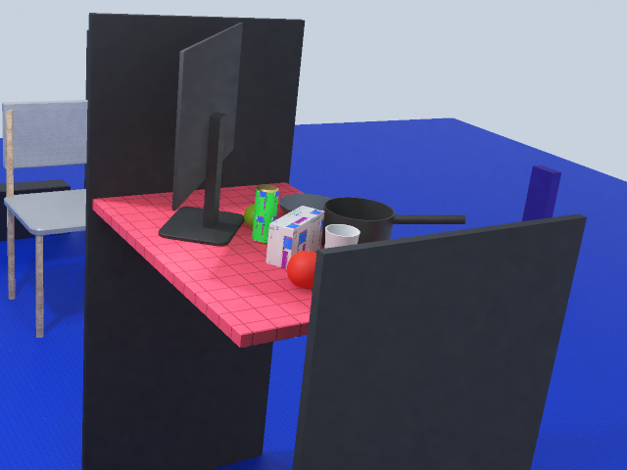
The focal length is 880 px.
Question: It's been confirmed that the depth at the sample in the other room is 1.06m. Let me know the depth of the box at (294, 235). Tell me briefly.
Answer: 1.93m or so.

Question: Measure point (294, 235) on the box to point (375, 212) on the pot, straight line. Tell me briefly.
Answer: Estimated: 0.32m.

